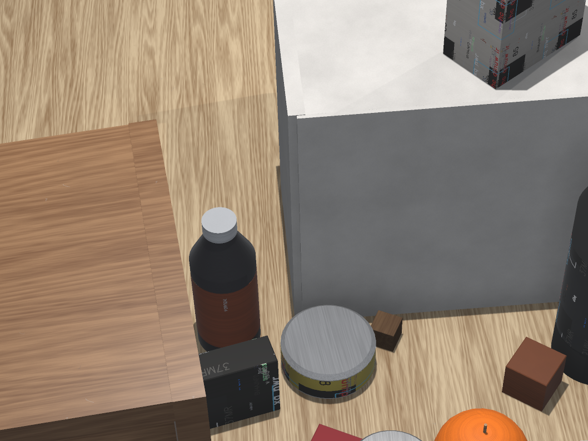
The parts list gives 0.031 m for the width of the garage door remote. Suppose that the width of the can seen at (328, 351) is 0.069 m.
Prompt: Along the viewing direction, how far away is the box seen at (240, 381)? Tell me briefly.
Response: 0.973 m.

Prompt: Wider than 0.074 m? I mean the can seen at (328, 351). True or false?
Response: false

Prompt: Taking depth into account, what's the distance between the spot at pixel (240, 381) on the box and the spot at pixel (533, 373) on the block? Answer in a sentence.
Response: I get 0.209 m.

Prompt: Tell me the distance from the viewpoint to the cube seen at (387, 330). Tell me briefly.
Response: 1.032 m.

